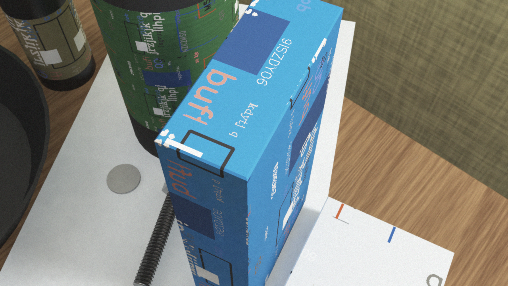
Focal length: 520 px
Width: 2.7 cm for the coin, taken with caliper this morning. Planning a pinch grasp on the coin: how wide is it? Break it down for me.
Actual size ≈ 2.7 cm (as stated)
There's nothing to calculate: the width is 2.7 cm.
